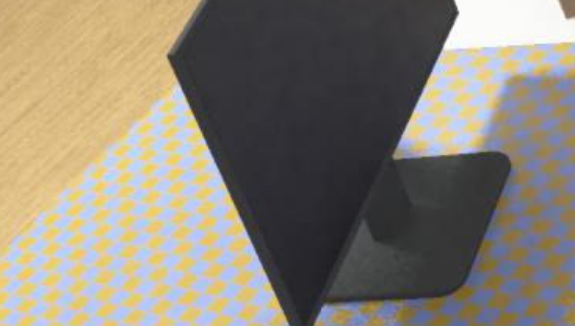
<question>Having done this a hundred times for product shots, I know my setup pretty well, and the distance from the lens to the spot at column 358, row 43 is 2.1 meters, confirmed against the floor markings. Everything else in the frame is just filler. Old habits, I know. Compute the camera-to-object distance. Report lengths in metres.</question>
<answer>2.1 meters</answer>
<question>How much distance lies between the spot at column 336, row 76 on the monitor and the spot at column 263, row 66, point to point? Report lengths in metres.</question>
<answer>0.14 meters</answer>
